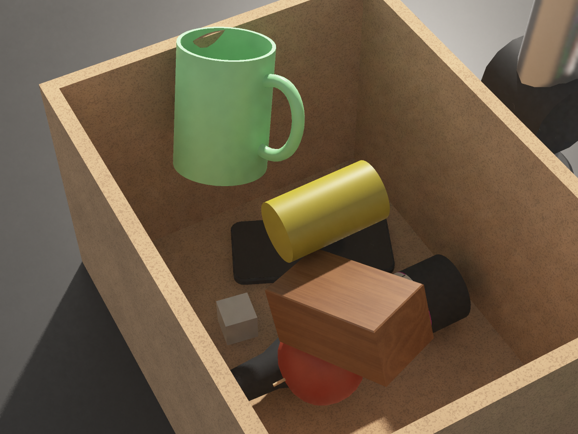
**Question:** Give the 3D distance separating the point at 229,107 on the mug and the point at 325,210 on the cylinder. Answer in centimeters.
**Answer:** 11.9 centimeters.

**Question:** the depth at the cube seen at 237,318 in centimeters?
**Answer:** 90.4 centimeters.

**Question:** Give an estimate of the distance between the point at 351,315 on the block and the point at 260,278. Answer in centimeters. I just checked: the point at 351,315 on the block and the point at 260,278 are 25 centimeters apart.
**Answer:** 25 centimeters.

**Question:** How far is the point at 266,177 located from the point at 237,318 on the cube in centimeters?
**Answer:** 17 centimeters.

